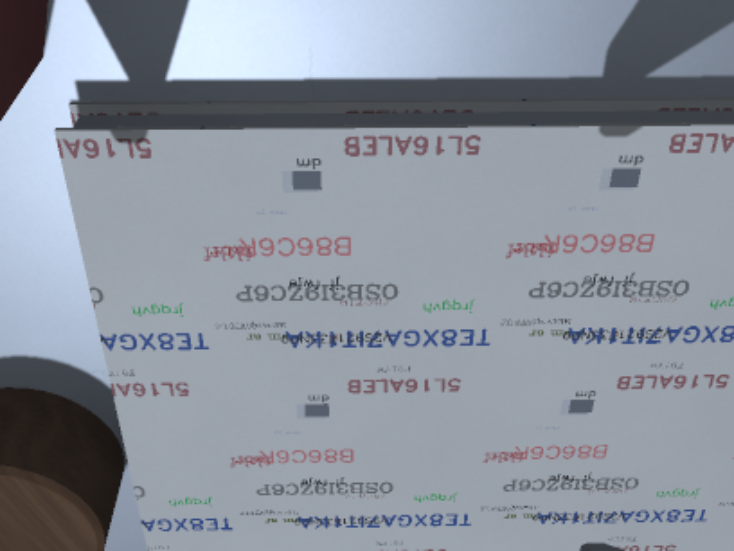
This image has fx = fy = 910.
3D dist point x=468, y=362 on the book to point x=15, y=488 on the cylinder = 4 inches
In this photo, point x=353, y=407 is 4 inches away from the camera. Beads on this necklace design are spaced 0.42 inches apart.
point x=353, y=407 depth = 4 inches
